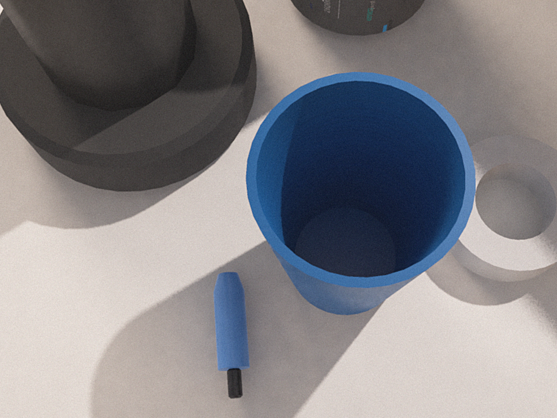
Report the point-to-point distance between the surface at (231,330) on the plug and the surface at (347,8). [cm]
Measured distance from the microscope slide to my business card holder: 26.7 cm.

14 cm

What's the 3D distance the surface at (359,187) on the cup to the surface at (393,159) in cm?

3.2 cm

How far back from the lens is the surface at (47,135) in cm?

29.8 cm

